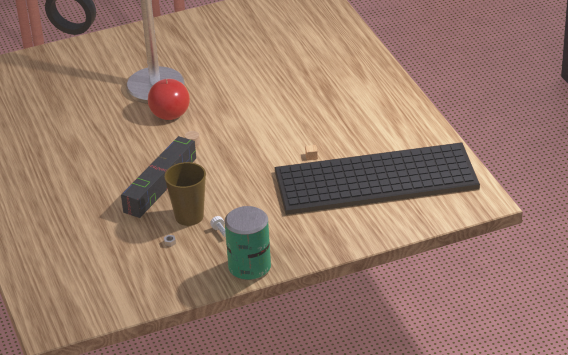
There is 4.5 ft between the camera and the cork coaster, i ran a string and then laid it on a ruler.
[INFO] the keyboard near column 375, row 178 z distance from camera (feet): 9.5
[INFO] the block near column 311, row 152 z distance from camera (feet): 9.7
